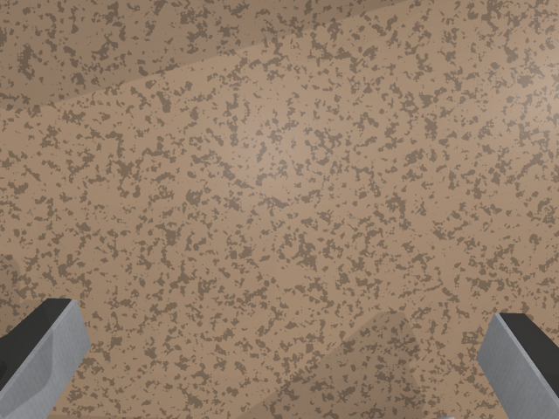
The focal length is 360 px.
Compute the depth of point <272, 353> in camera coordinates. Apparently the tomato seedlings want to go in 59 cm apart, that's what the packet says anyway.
I'd estimate 10.8 cm.
